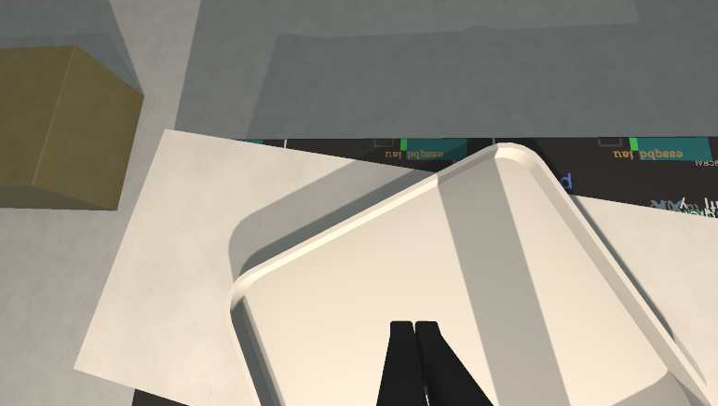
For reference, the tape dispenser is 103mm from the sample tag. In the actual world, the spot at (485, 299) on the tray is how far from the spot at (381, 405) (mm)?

About 266mm.

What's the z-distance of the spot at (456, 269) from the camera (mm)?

About 322mm.

